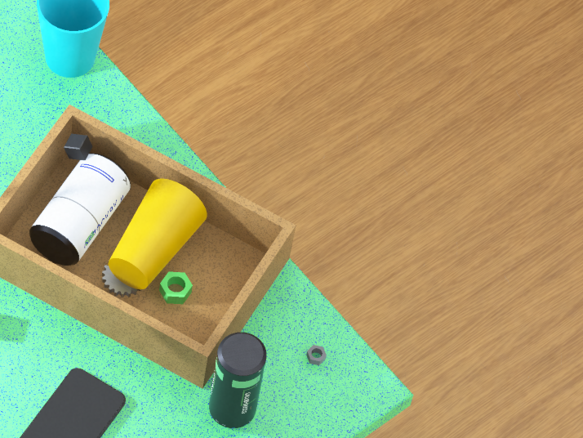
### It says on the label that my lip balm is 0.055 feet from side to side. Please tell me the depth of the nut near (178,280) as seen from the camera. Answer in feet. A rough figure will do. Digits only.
10

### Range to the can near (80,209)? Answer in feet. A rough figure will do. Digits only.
10

